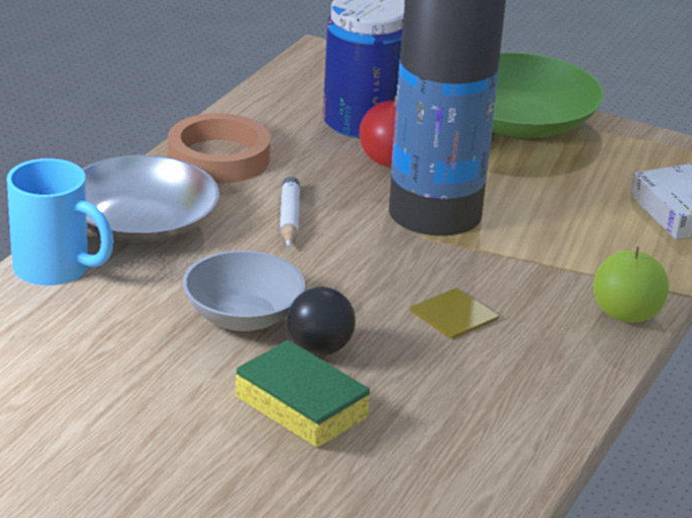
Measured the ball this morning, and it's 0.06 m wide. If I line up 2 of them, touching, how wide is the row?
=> 0.12 m.
